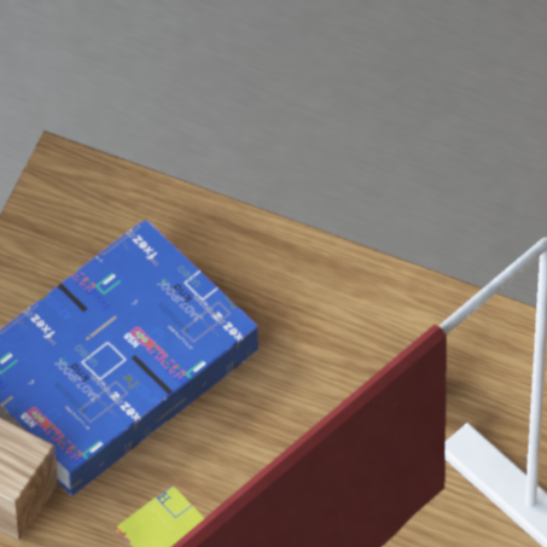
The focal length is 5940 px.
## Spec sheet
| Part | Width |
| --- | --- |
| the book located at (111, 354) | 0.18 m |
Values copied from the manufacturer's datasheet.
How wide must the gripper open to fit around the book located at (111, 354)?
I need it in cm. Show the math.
Real size ~ 18.0 cm (as stated)
So the width is 18.0 cm.
